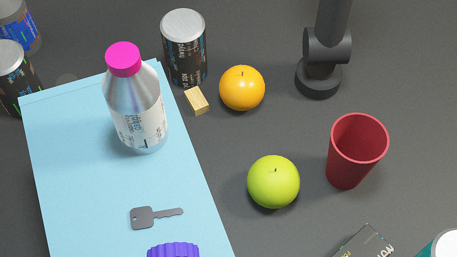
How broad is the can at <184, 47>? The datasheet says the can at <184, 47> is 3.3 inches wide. 3.3 inches
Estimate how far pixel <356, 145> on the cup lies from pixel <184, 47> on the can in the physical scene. 14.8 inches
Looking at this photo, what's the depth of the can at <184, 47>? 39.1 inches from the camera.
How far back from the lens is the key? 27 inches from the camera.
